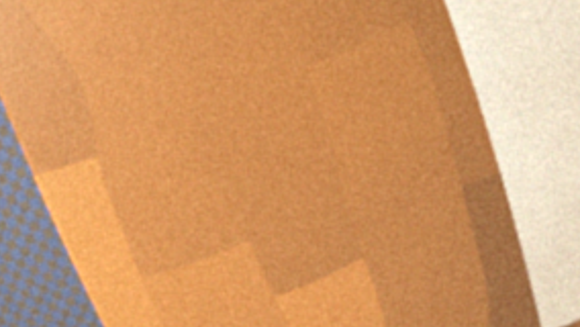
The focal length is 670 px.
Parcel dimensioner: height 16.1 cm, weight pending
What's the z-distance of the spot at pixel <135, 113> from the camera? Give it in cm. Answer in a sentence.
Its depth is about 22.6 cm.
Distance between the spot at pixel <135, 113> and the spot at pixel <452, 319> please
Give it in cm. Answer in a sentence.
I'd say 14.4 cm.
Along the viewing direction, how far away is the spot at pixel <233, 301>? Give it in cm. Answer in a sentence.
The spot at pixel <233, 301> sits about 25 cm away.
